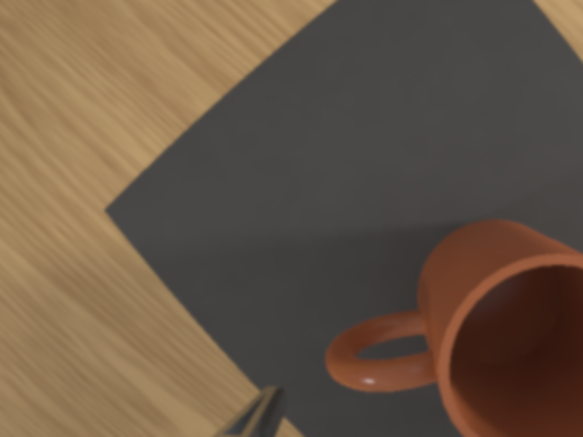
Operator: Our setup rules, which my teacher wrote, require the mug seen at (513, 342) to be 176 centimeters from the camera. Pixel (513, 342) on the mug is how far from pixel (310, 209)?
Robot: 10.6 centimeters.
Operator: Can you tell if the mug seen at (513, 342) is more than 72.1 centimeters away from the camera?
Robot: No.
